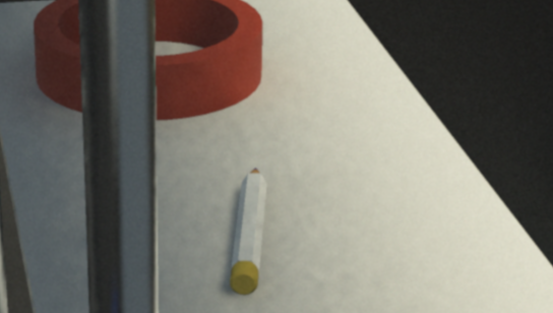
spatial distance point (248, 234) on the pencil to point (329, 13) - 238 mm.
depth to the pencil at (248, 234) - 552 mm.
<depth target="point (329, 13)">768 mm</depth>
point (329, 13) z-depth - 768 mm.
